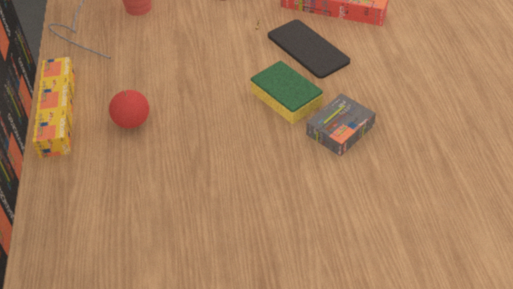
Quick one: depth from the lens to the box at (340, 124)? 95.4 cm
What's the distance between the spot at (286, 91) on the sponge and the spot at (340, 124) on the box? 10.5 cm
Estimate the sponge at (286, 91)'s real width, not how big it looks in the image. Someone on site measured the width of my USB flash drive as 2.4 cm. 7.4 cm
